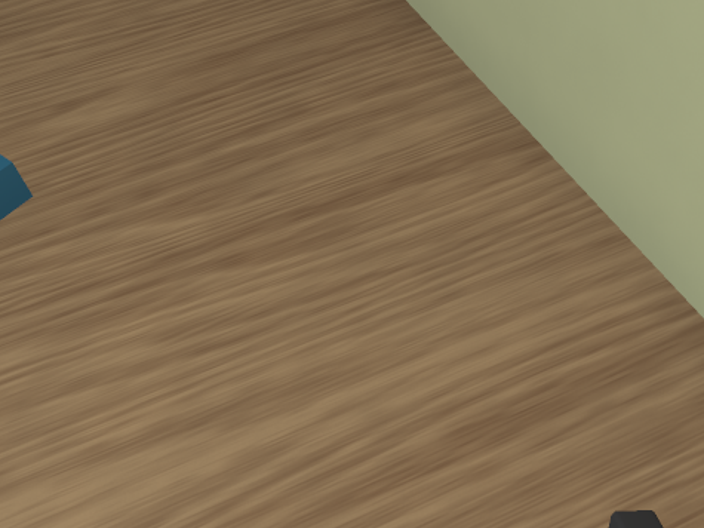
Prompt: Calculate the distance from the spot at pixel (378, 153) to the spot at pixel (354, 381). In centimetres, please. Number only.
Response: 14

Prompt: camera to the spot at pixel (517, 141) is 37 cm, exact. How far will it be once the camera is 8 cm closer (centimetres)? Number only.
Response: 29

